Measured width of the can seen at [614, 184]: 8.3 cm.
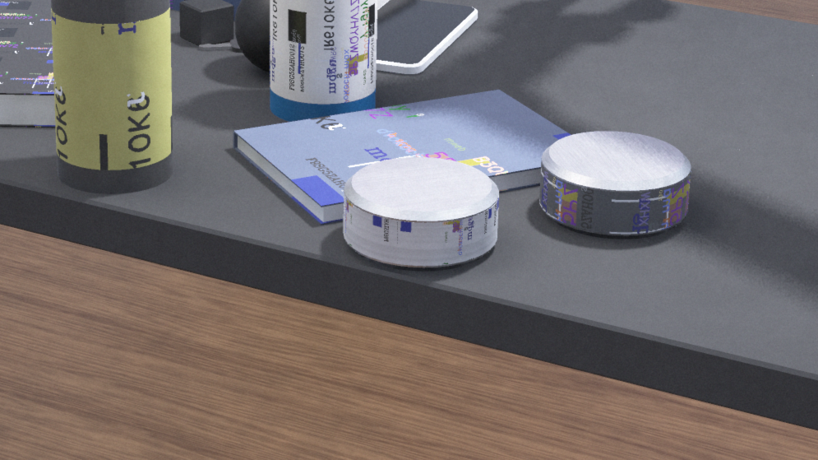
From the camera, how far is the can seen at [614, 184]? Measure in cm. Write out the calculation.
Actual size ~ 8.3 cm (as stated)
Opposite edges: (540, 179), (689, 190)
Size in pixels = sqrt((689 - 540)**2 + (190 - 179)**2) = 149 px
Focal length ~ 2000 px
Distance = focal length * actual size / size in pixels = 2000 * 8.3 / 149 = 111.4 cm
